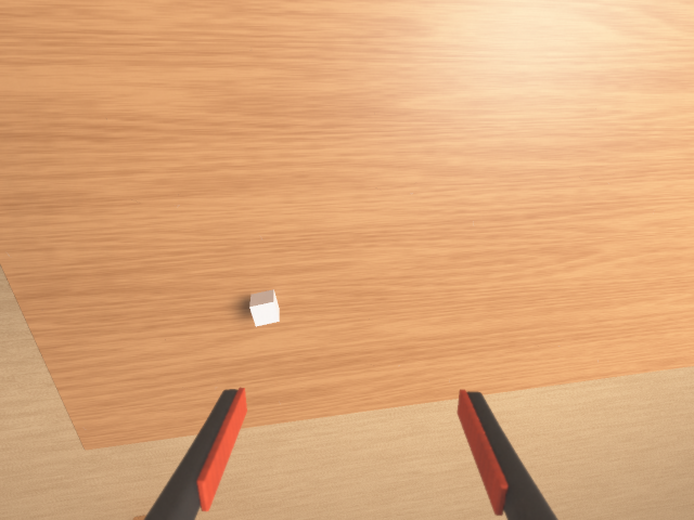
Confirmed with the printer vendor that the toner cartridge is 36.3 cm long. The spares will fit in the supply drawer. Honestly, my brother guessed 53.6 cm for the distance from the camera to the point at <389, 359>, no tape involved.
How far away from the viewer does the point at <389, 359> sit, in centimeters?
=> 47.5
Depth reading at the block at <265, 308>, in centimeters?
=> 38.4
